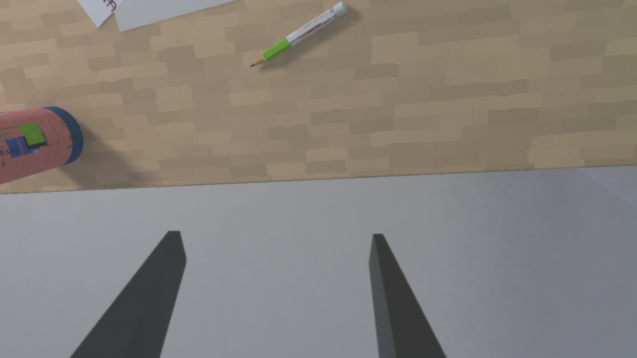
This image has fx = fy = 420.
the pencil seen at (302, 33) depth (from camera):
0.338 meters.
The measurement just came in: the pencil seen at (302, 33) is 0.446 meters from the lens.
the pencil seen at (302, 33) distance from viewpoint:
0.446 meters.
